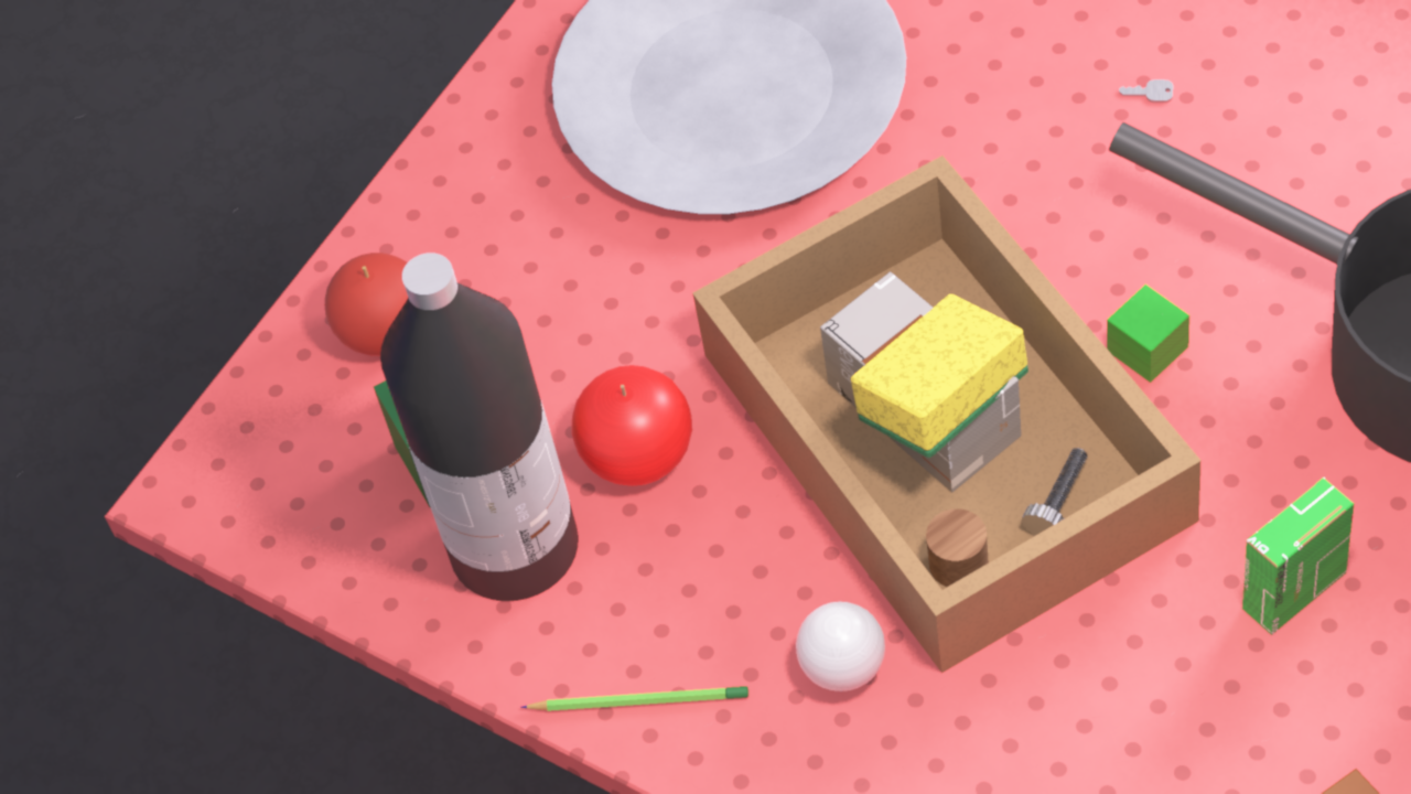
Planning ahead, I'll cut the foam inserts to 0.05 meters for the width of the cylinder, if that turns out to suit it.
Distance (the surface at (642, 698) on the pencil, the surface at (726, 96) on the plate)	0.5 meters
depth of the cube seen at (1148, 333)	2.08 meters
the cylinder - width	0.04 meters
